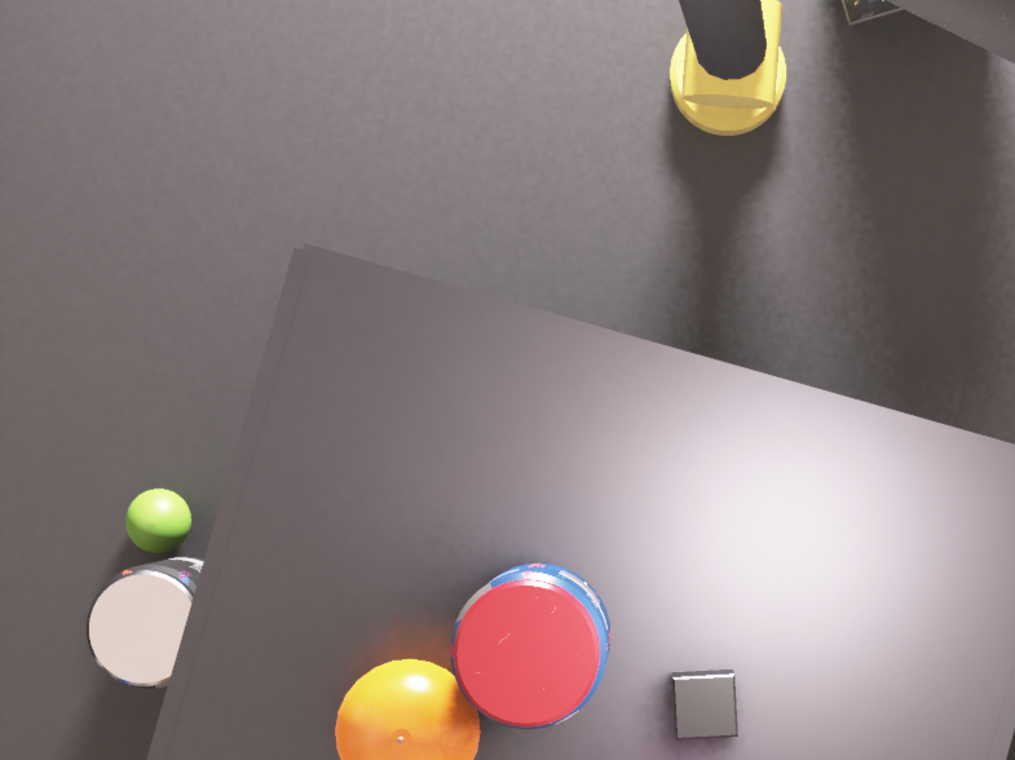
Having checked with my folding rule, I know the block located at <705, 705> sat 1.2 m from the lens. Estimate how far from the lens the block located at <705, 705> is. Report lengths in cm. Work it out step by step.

Depth ≈ 120.0 cm (from the question)
So the depth is 120.0 cm.
